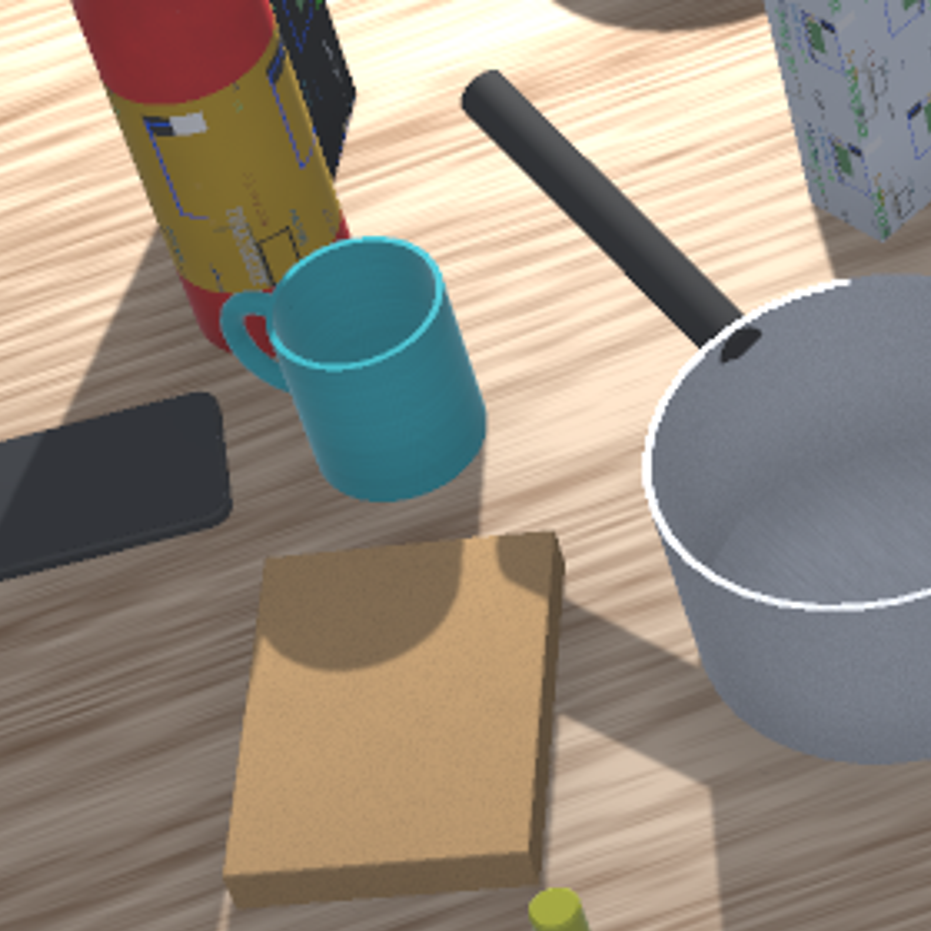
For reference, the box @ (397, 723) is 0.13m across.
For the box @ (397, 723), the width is 0.13m.
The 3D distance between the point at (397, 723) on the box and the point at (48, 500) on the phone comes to 0.23m.
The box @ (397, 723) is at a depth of 1.77m.
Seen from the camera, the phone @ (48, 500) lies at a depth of 1.91m.
